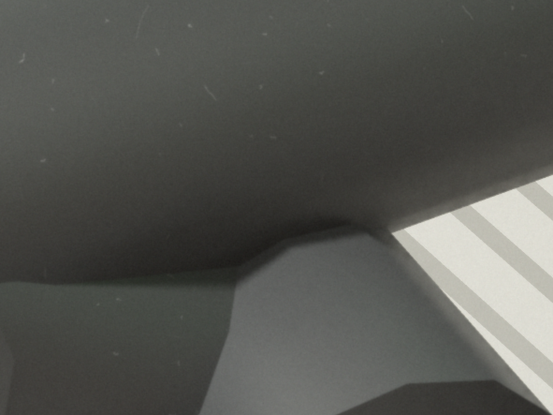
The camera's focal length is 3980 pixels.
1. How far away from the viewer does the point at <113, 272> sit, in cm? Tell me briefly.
Roughly 58.8 cm from the viewpoint.
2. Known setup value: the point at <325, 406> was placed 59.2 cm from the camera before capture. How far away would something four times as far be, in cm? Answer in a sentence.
That comes to 236.8 cm.
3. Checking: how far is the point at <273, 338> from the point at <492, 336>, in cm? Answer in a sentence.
I get 32.2 cm.
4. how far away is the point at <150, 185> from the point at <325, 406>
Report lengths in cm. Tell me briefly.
Straight line: 4.2 cm.
